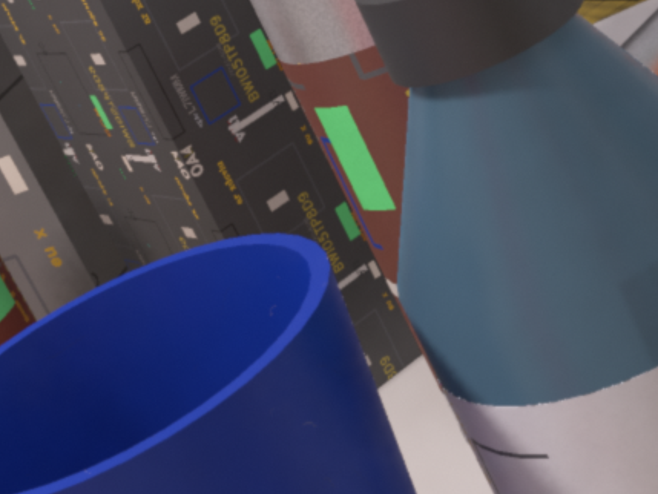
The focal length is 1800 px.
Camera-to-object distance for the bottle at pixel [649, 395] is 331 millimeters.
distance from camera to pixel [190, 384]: 402 millimeters
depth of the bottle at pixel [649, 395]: 331 millimeters
